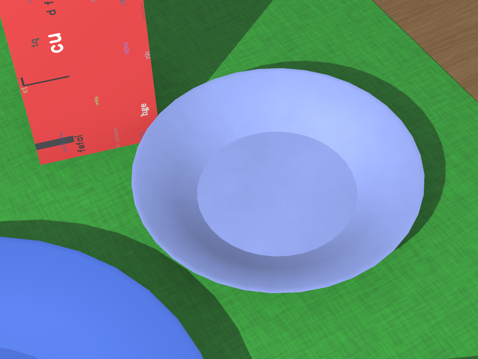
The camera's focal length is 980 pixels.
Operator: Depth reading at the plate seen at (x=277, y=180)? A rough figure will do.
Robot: I'd estimate 56 centimeters.
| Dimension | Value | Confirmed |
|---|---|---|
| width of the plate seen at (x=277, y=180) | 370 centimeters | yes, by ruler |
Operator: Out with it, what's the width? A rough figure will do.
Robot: Roughly 16 centimeters. The 370 centimeters figure must have the wrong number or unit.
